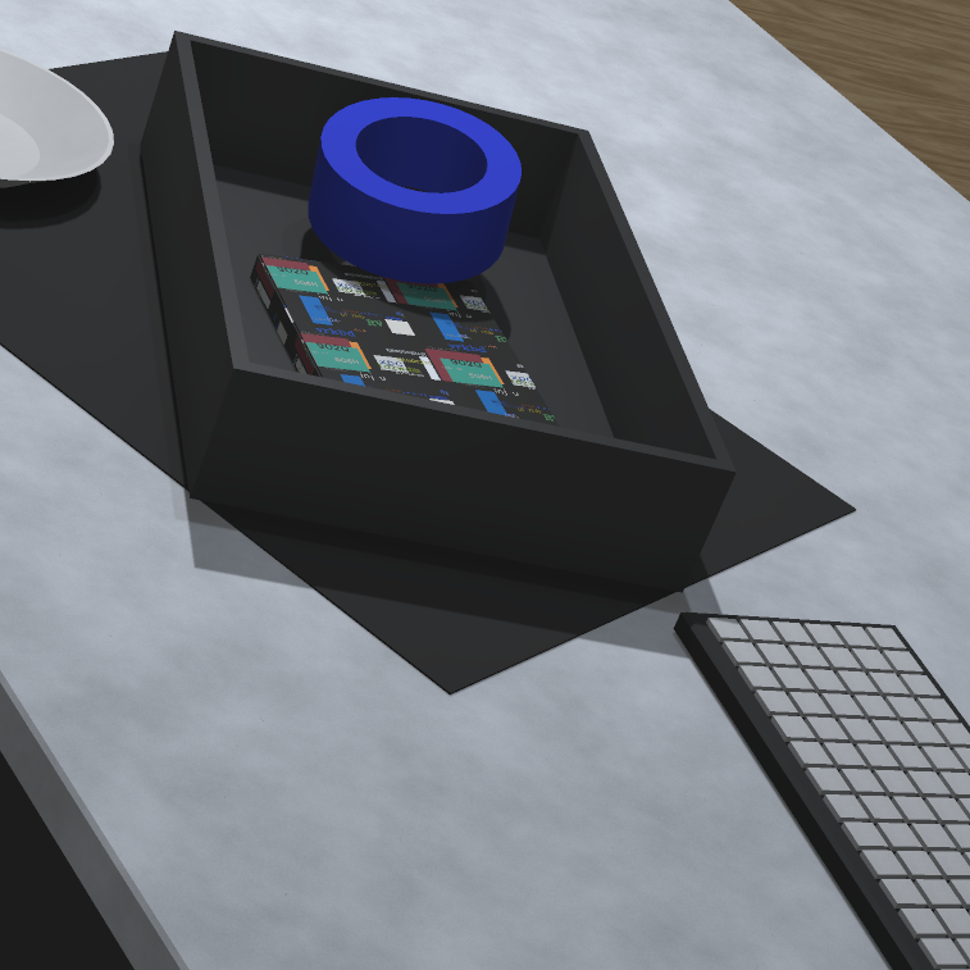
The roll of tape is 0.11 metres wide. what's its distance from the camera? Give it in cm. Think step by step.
Real size = 11.0 cm (given)
Endpoints: (315, 167), (512, 214)
Size in the image = √((512 − 315)² + (214 − 167)²) = 203 px
Focal length ≈ 2830 px
Distance from the camera = focal length × real size / size in the image = 2830 × 11.0 / 203 = 153.3 cm
